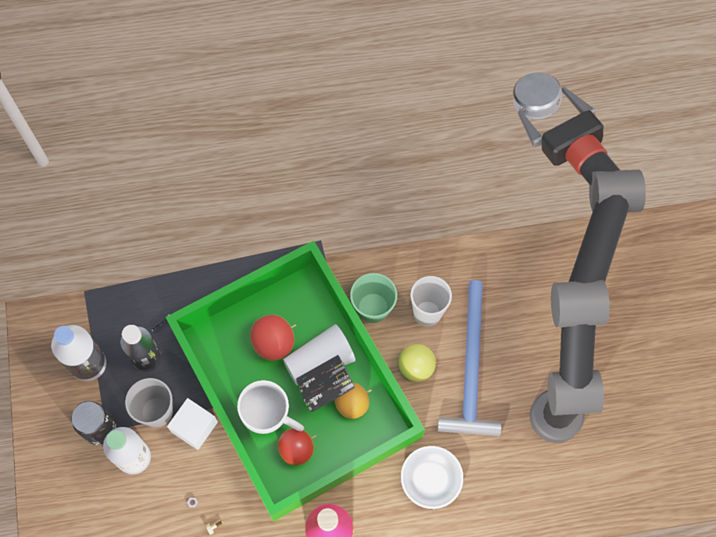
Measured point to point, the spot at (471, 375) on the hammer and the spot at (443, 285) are 0.6 ft apart.
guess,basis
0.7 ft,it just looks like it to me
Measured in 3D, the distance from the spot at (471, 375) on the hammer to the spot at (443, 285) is 0.6 ft.
